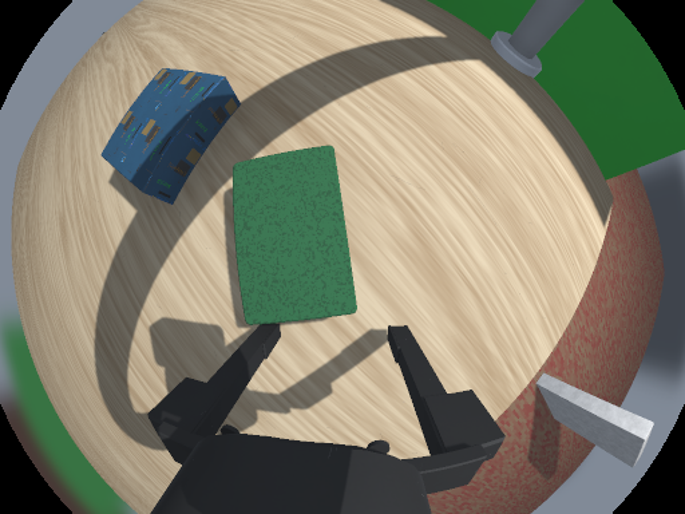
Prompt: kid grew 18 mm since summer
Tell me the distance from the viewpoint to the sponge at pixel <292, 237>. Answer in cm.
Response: 13.7 cm

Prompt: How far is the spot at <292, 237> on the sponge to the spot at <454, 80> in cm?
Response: 23.9 cm

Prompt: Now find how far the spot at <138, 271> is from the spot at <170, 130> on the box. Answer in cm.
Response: 13.5 cm

